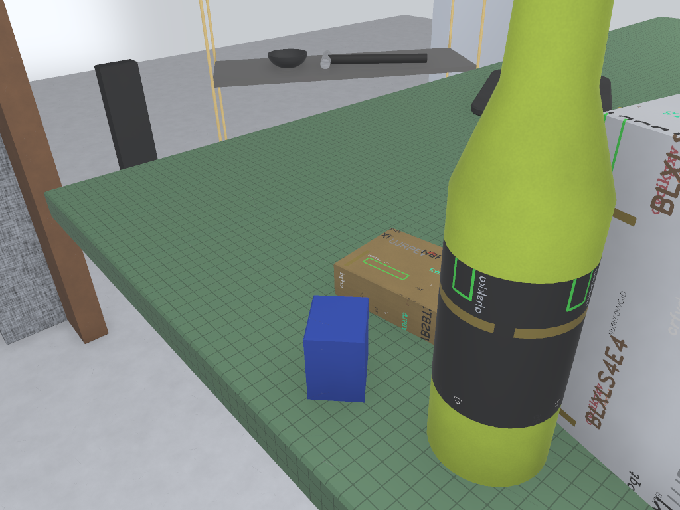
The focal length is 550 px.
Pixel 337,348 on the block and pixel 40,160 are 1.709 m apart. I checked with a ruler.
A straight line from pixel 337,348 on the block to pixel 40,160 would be 1.709 m long.
